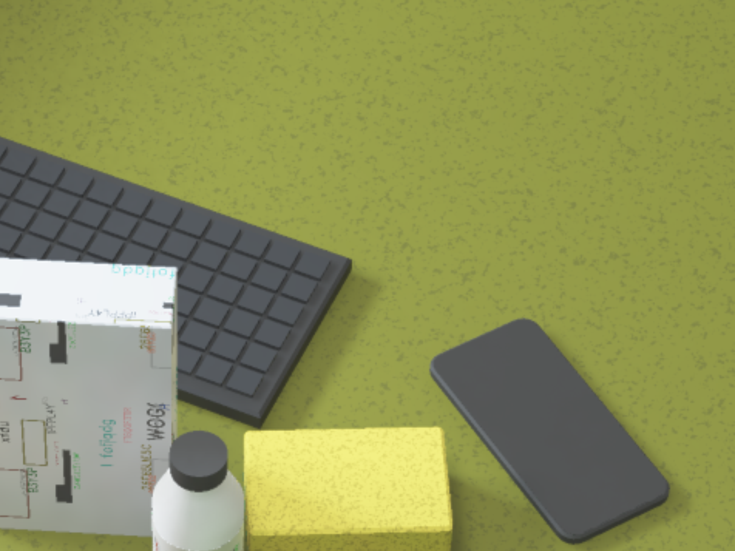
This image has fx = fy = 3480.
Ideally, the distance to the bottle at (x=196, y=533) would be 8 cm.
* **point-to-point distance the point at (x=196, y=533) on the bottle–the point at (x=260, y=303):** 23 cm
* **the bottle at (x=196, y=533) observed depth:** 179 cm
